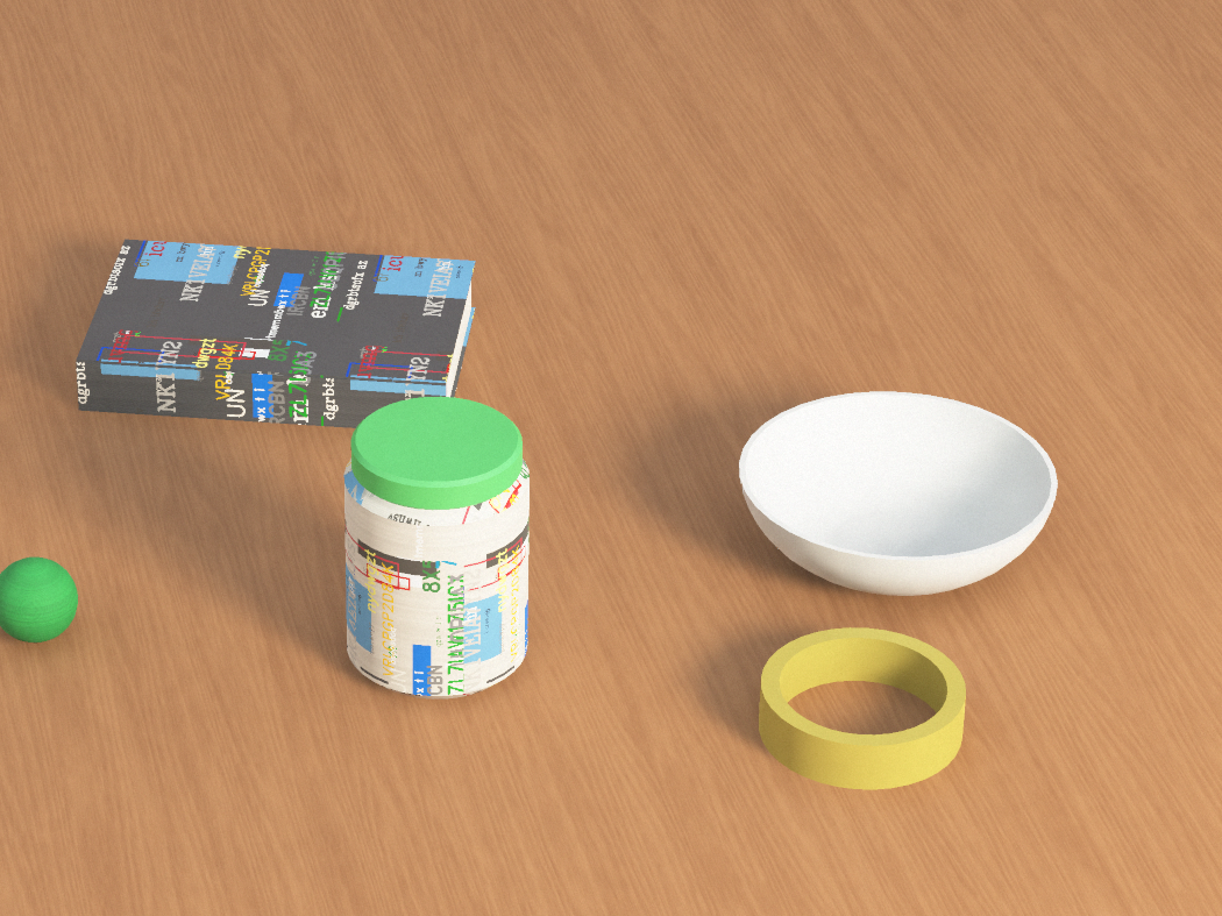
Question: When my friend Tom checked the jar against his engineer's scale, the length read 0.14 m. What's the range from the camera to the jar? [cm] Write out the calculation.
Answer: True size ≈ 14.0 cm (from the question)
Endpoints: (437, 397), (437, 698)
Size in pixels = 698 - 397 = 301 px
Focal length ≈ 3940 px
Distance = focal length × true size / size in pixels = 3940 × 14.0 / 301 = 183.3 cm
